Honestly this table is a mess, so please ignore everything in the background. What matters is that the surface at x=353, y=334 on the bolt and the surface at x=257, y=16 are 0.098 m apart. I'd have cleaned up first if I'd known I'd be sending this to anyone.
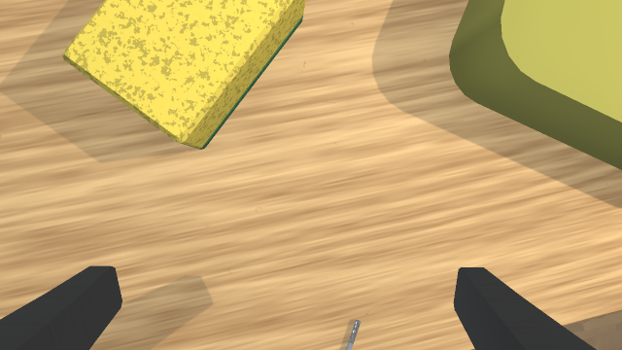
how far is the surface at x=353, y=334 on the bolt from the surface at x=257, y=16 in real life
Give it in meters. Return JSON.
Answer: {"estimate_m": 0.098}
